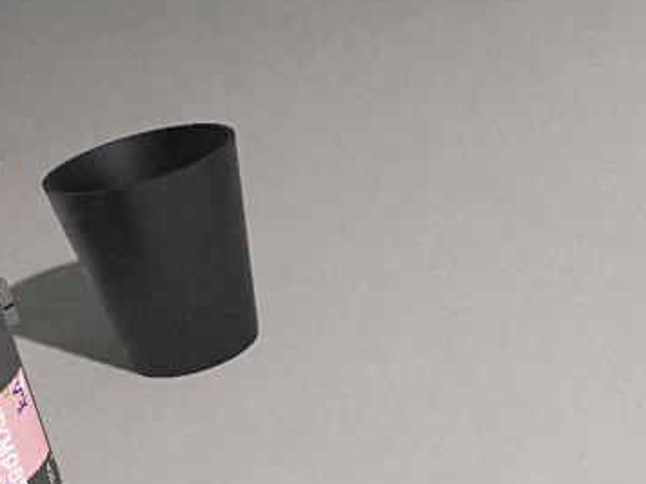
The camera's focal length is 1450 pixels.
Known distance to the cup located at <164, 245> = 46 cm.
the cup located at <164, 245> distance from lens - 46 cm.
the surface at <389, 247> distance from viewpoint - 54.8 cm.
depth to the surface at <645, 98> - 64.6 cm.
